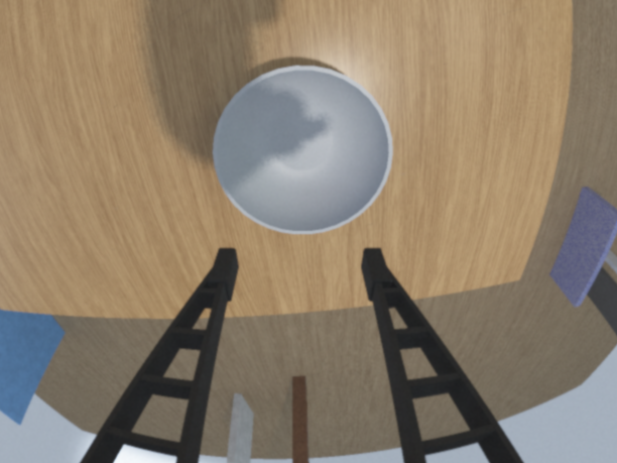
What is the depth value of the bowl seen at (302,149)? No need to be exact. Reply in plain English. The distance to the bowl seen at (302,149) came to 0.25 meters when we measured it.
0.25 meters from the camera.
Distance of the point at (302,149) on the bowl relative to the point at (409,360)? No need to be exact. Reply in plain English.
It comes to 2.12 meters.
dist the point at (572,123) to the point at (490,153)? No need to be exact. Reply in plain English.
I get 1.43 meters.
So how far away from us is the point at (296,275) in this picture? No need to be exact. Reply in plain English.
The camera is 0.33 meters from the point at (296,275).
